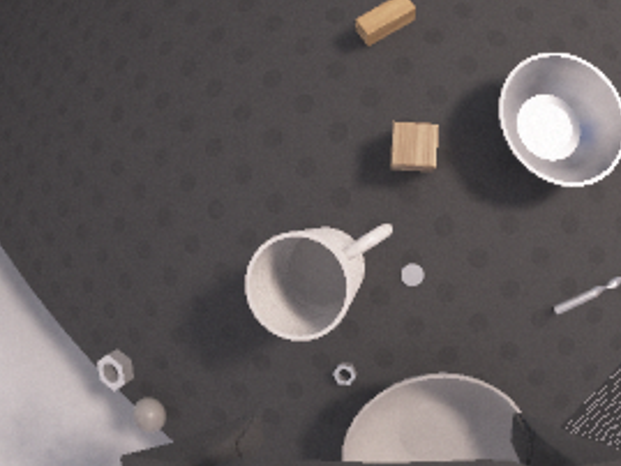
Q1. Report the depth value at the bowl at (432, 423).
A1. About 14.2 inches.

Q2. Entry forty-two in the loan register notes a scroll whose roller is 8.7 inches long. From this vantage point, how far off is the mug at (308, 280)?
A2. The mug at (308, 280) sits about 15 inches away.

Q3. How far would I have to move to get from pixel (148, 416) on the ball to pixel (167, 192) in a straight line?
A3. Approximately 9.3 inches.

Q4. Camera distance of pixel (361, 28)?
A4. Depth: 13.5 inches.

